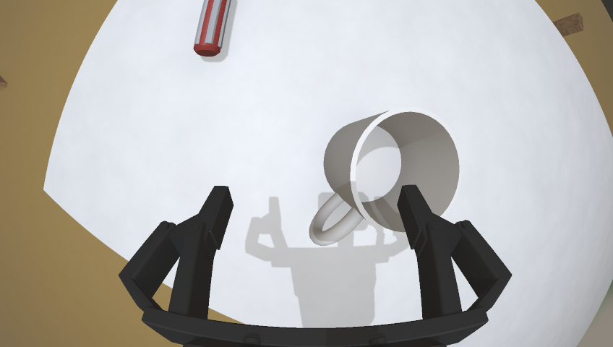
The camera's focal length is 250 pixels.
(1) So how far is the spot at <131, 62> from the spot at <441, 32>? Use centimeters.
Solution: 32.8
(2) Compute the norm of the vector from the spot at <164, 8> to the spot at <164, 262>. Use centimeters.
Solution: 24.6
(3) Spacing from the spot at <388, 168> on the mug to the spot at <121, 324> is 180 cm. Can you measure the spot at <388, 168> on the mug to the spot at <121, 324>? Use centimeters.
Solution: 180
